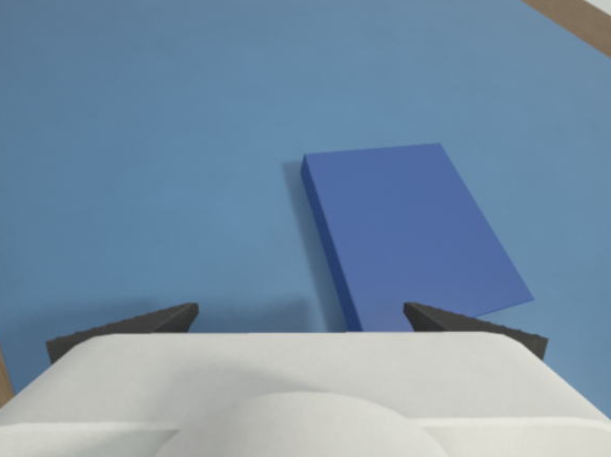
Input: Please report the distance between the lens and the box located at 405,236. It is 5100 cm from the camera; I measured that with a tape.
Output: Roughly 20.4 cm. The 5100 cm figure must have the wrong number or unit.
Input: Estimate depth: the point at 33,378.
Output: 15.2 cm
